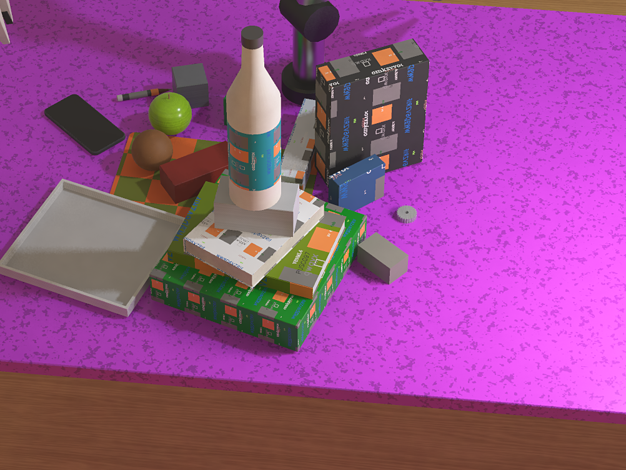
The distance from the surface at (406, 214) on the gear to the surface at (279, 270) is 0.28 m.
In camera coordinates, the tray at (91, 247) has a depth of 2.79 m.
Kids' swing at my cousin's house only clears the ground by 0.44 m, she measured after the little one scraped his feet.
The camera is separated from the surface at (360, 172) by 2.81 m.
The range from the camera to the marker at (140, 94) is 3.03 m.
